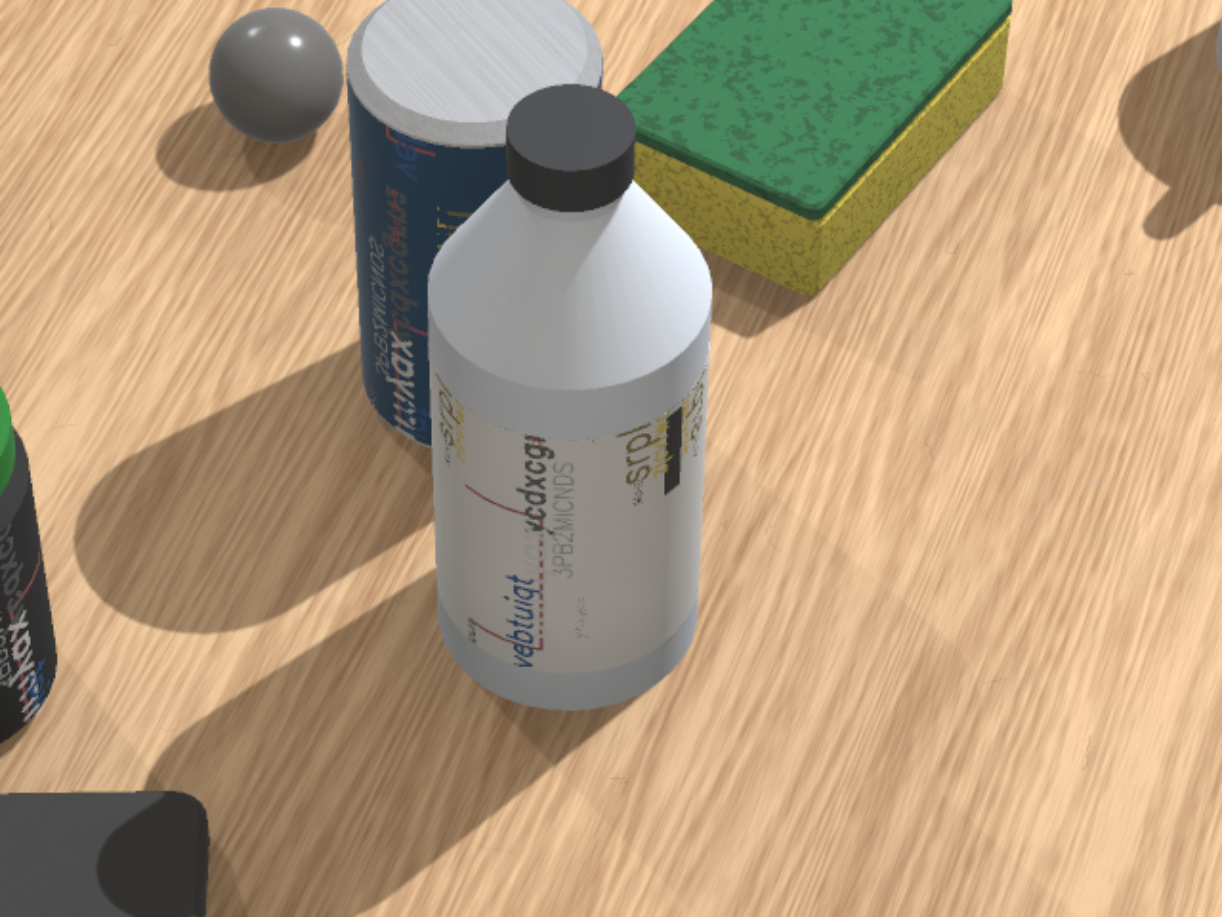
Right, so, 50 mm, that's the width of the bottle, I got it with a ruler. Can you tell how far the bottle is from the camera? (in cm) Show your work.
Actual span ≈ 5.0 cm, as given
Edges: (430, 397), (707, 397)
Span in pixels = 707 − 430 = 277 px
Focal length ≈ 3710 px
Depth = focal length × actual span / span in pixels = 3710 × 5.0 / 277 = 67.0 cm
